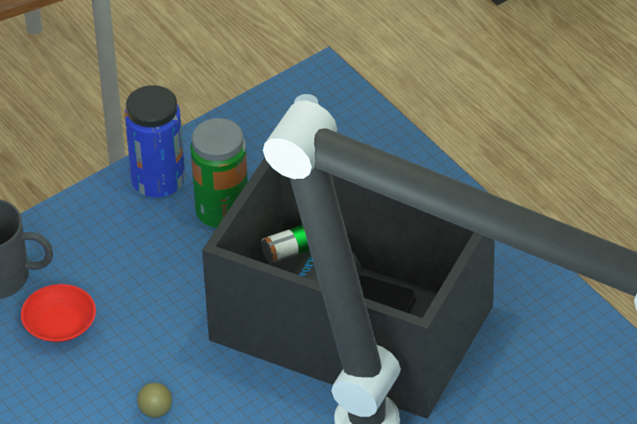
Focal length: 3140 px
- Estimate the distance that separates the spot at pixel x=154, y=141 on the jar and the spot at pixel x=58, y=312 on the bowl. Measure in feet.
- 0.8 feet
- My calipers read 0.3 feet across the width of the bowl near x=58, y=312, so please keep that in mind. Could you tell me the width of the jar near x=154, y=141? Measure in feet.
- 0.2 feet
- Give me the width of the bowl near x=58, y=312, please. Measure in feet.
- 0.3 feet
